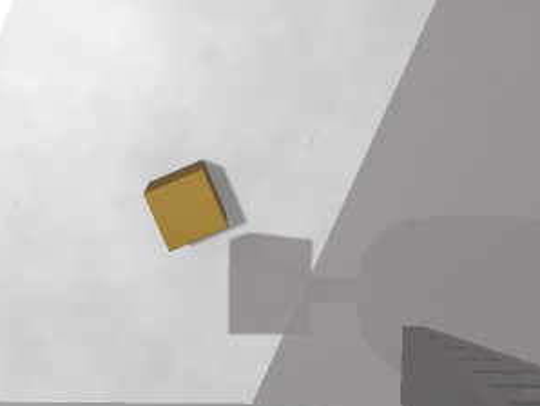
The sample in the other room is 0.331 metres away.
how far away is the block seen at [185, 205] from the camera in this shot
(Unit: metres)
0.353 metres
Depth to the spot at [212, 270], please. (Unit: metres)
0.4 metres
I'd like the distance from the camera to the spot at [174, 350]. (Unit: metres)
0.409 metres
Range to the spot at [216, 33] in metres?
0.368 metres
